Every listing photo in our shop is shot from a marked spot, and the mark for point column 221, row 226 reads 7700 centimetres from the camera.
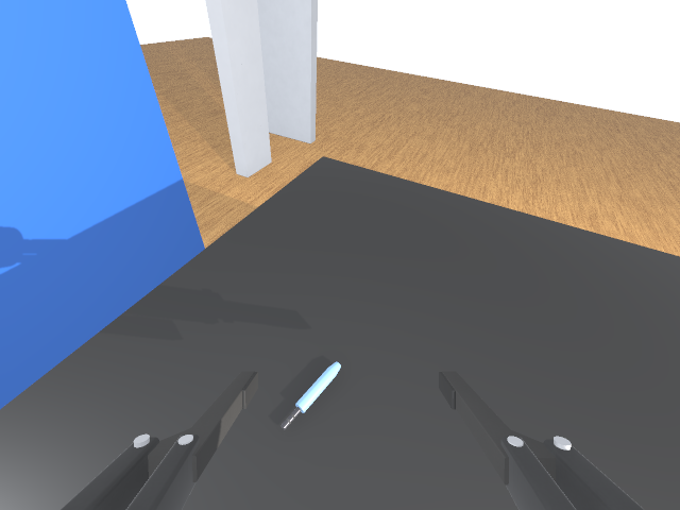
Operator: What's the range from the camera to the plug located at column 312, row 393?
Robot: 18.4 centimetres.
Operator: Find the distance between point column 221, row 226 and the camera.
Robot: I think there's been a mix-up: it looks like 130.7 centimetres, not 7700 centimetres.
